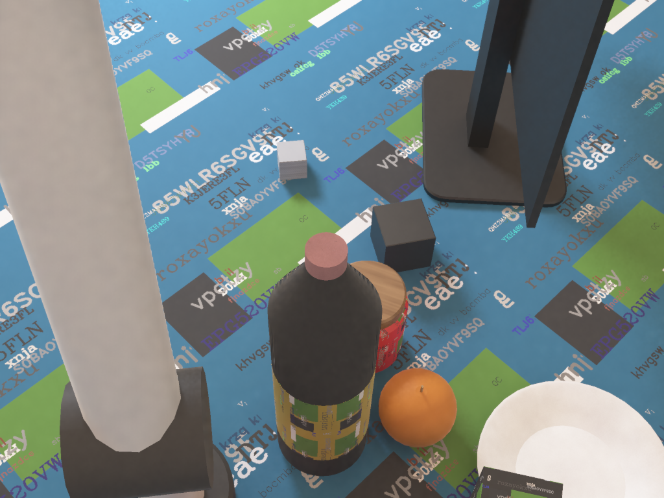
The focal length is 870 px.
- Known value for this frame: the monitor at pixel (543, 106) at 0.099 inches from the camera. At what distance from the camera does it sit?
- Roughly 30.6 inches. The 0.099 inches figure must have the wrong number or unit.
